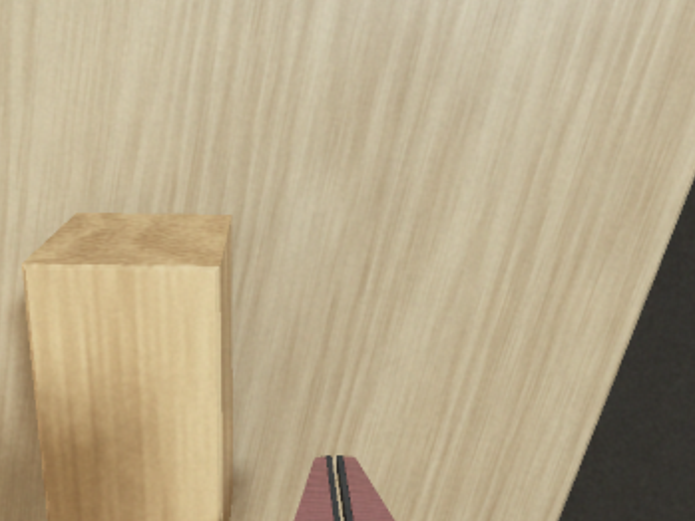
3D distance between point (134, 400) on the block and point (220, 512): 36 mm
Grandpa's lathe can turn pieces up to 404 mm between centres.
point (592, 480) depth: 574 mm
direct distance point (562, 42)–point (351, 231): 72 mm
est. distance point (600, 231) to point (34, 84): 159 mm
